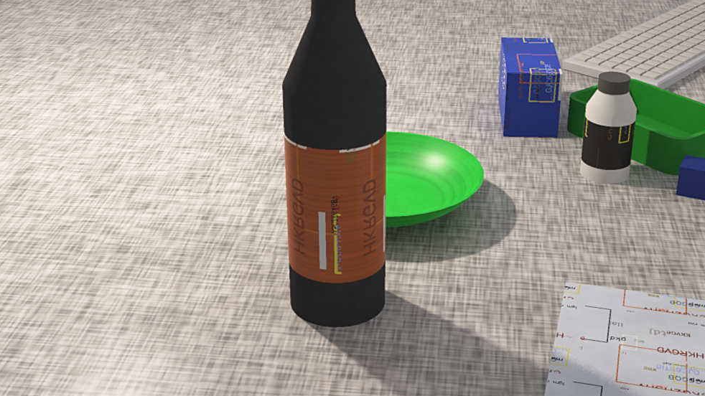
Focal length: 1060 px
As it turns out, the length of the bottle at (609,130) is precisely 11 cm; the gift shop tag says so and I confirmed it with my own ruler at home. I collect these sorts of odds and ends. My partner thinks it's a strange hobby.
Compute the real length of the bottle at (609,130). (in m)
0.11 meters.
